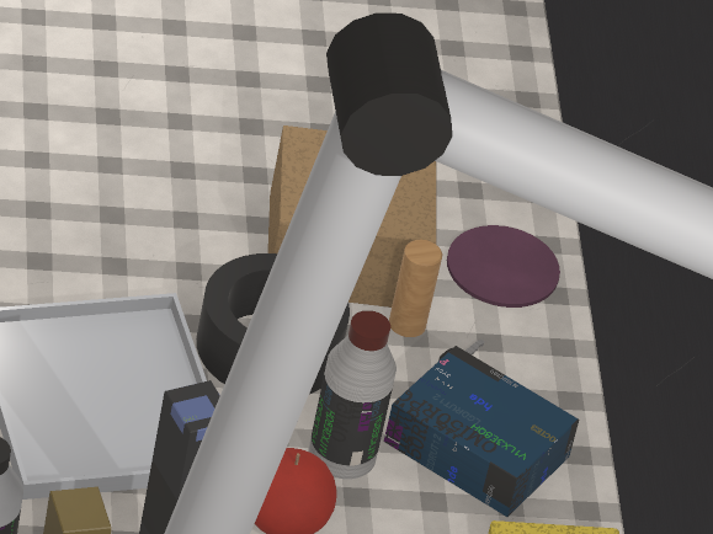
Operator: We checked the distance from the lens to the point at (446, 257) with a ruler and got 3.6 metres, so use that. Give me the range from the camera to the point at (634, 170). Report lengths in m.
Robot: It's 2.78 metres away.
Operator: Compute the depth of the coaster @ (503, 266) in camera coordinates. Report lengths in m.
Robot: 3.6 metres from the camera.
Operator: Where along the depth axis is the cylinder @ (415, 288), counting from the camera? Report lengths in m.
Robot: Depth: 3.49 metres.
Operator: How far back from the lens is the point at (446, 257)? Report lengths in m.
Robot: 3.6 metres, going by the figure you gave.
